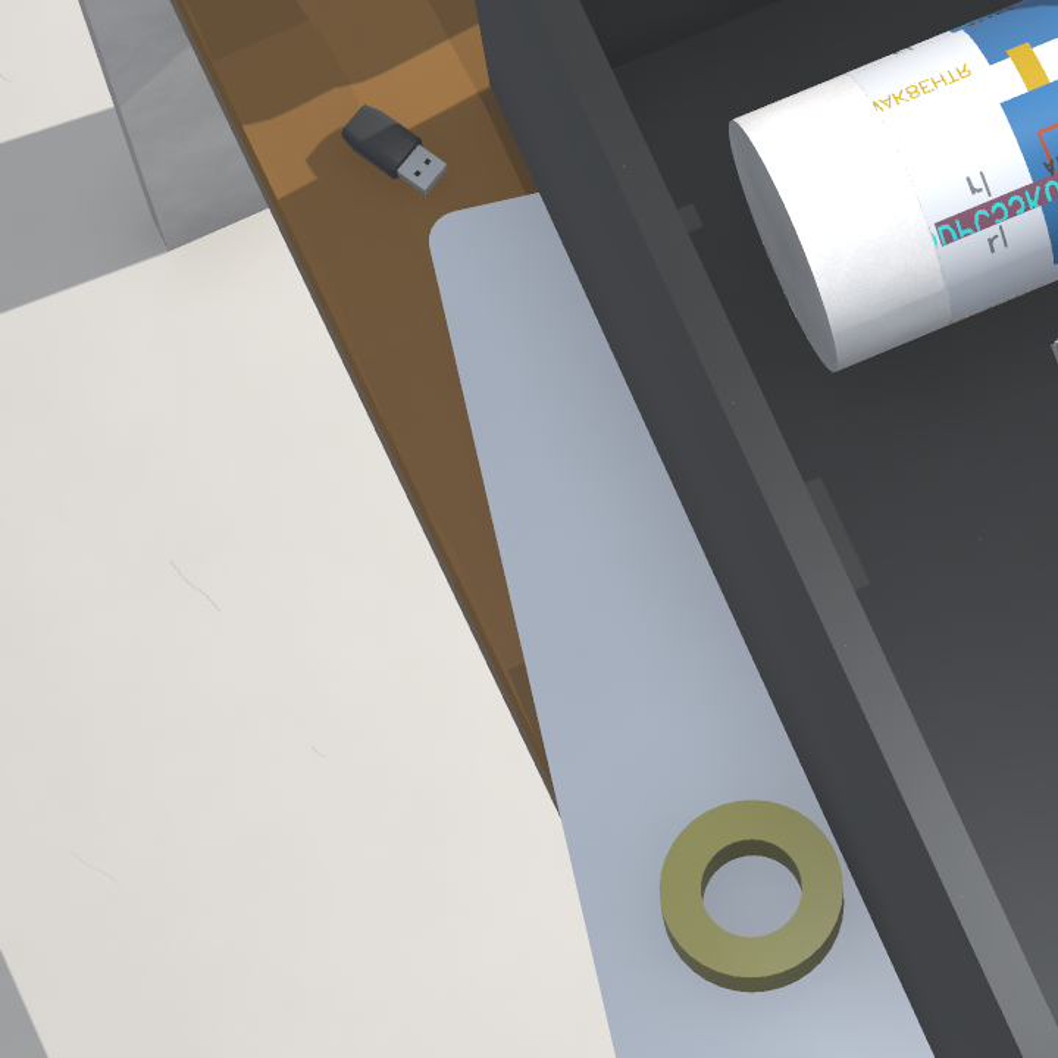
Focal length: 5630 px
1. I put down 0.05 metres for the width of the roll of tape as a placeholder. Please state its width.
0.06 metres.
